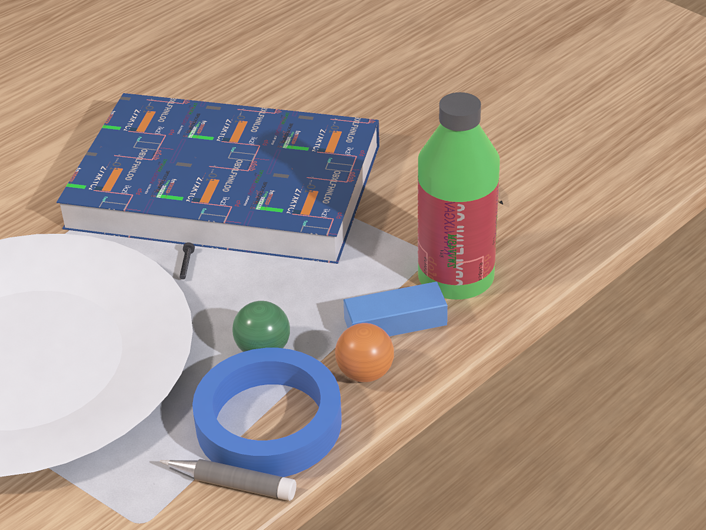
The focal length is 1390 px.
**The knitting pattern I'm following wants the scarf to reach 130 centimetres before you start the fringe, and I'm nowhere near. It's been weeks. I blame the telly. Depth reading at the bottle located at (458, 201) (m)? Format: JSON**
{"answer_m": 1.018}

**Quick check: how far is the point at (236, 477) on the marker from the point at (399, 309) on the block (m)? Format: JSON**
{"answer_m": 0.191}

